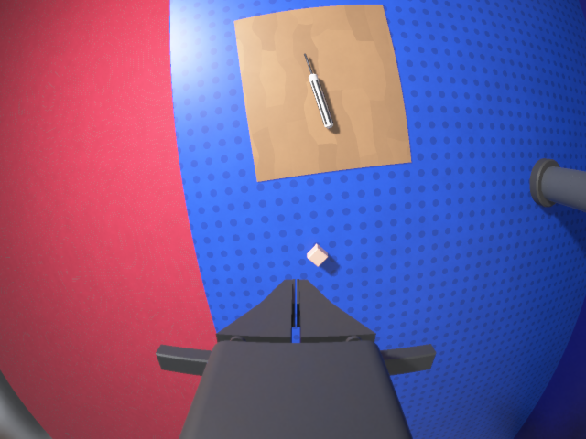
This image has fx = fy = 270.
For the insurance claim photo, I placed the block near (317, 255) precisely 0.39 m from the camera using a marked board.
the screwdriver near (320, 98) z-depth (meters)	0.345
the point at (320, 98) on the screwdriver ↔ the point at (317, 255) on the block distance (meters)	0.22
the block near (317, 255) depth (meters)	0.39
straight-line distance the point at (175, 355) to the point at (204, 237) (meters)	0.35
